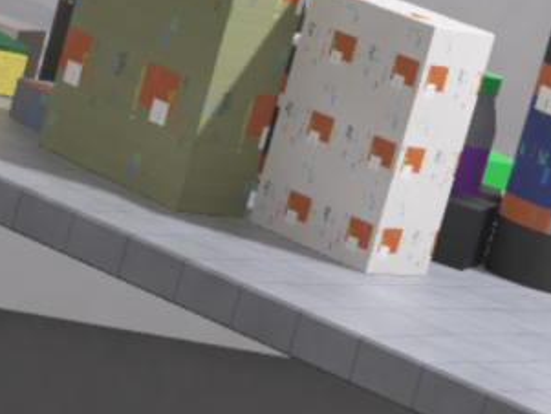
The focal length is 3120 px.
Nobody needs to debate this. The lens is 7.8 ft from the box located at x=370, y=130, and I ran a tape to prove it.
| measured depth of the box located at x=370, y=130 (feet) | 7.8 |
